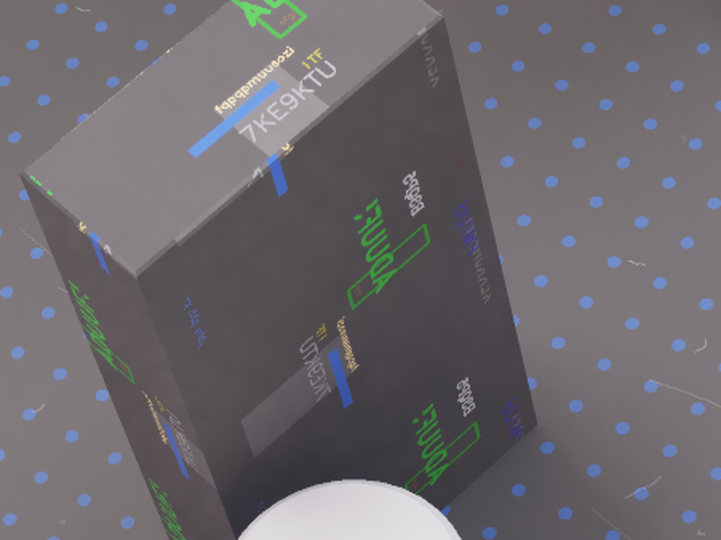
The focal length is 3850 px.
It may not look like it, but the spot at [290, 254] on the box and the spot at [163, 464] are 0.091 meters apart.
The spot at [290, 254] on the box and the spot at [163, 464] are 0.091 meters apart.
